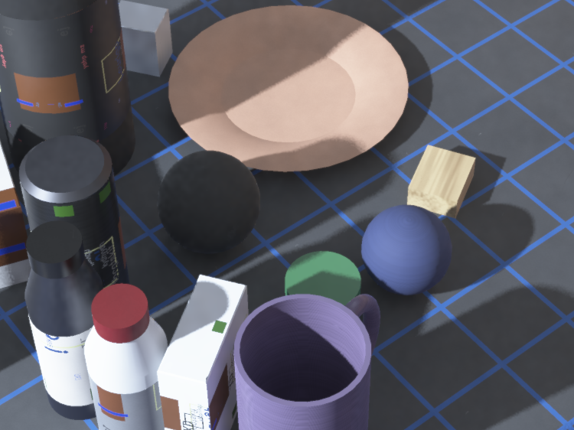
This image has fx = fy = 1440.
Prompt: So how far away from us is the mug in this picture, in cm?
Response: 82.9 centimetres.

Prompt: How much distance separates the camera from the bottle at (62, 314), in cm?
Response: 78.6 centimetres.

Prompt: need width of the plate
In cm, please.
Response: 17.1 centimetres.

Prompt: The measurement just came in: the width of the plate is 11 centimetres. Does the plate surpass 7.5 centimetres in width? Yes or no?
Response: Yes.

